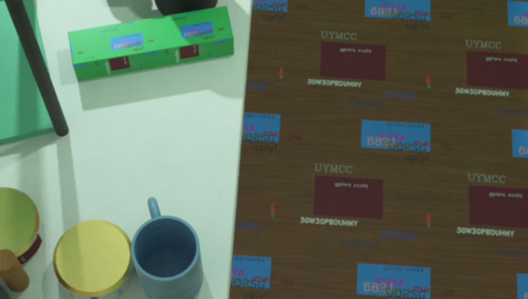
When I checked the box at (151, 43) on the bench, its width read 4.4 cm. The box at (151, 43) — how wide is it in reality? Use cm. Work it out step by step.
True size ≈ 4.4 cm (as stated)
There's nothing to calculate: the width is 4.4 cm.
